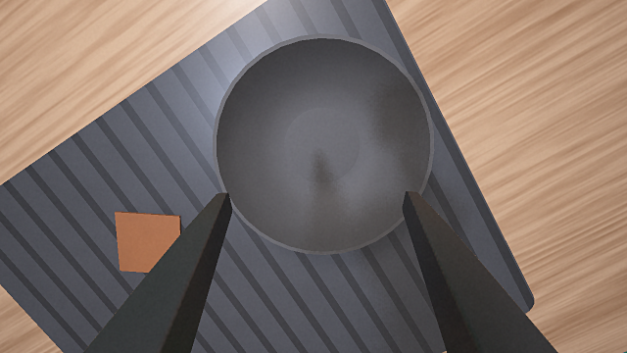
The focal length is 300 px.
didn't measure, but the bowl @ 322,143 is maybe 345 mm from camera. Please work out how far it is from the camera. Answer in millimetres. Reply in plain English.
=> 270 mm from the camera.
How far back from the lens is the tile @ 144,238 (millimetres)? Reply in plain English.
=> Around 294 mm.
